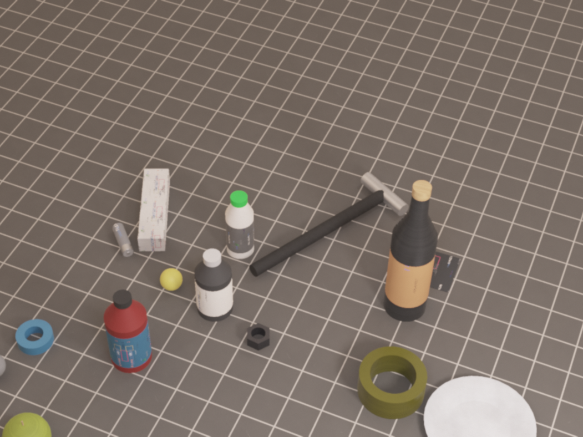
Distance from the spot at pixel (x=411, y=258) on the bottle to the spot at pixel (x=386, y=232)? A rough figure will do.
1 ft
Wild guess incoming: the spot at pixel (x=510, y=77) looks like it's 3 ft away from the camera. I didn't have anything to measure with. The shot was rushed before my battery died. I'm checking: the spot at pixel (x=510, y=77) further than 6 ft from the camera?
yep
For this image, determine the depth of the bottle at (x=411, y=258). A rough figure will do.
6 ft
